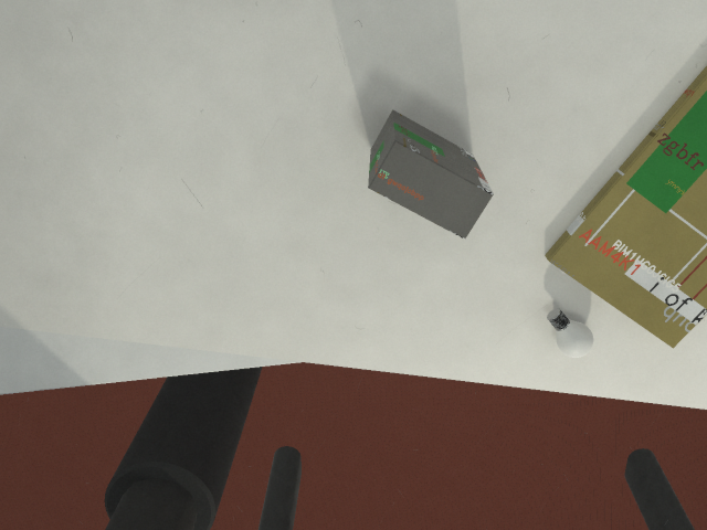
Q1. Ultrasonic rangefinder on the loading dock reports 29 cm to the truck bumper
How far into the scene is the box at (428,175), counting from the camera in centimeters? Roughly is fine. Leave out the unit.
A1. 38

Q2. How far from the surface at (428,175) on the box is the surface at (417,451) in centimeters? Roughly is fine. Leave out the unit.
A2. 123

